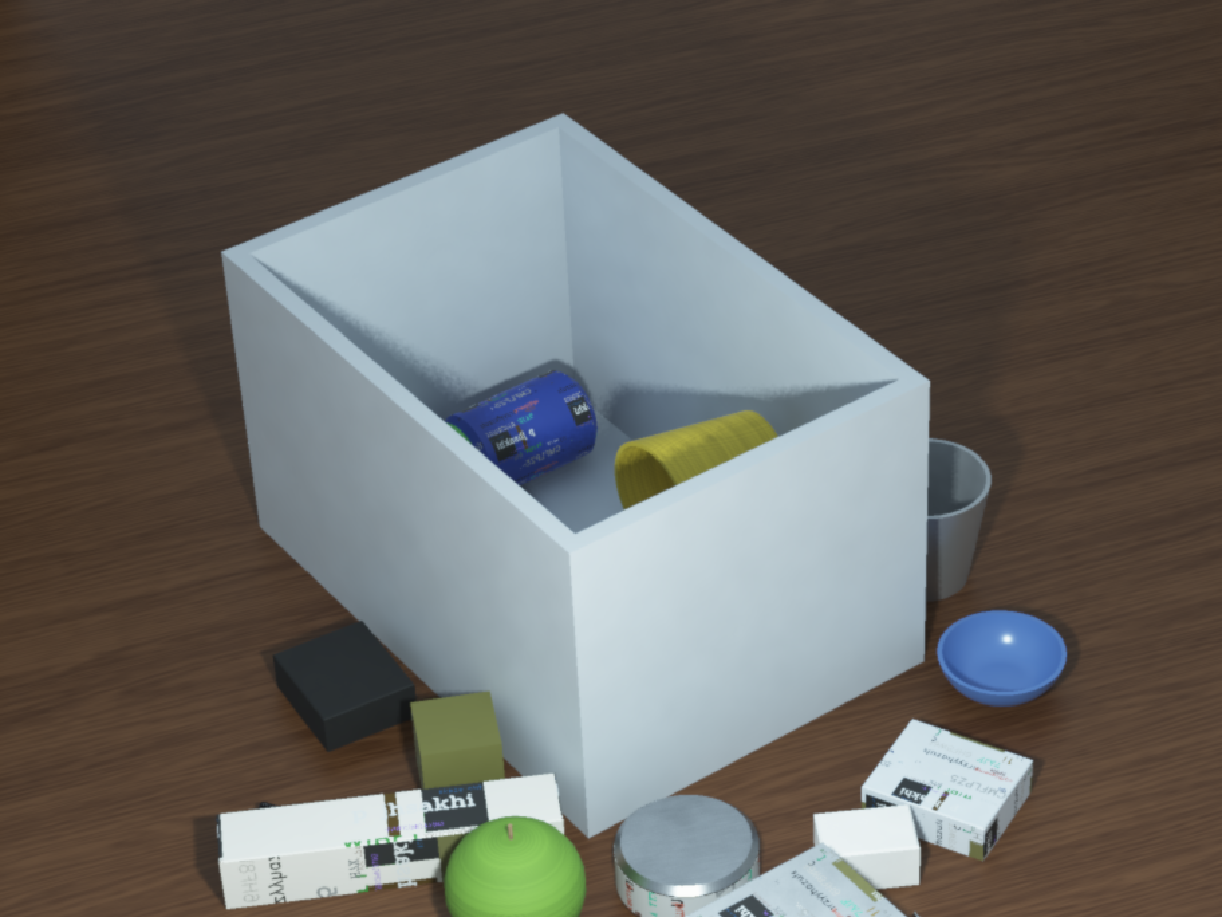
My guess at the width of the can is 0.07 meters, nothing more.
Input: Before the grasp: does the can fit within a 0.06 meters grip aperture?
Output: no
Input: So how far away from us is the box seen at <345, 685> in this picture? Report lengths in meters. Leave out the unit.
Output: 2.12
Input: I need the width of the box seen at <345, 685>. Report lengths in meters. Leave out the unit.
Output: 0.07
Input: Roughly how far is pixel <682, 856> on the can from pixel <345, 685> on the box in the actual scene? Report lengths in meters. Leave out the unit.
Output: 0.27
